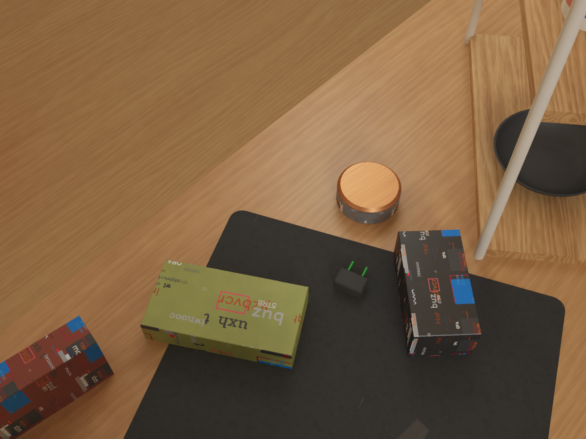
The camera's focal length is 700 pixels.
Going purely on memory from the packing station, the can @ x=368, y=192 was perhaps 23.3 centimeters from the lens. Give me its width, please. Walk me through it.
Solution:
Distance: about 91.3 cm
Endpoints: (337, 189), (400, 196)
Span in pixels = sqrt((400 - 337)^2 + (196 - 189)^2) = 63 px
True span = distance * span in pixels / focal length = 91.3 * 63 / 700 = 8.2 cm
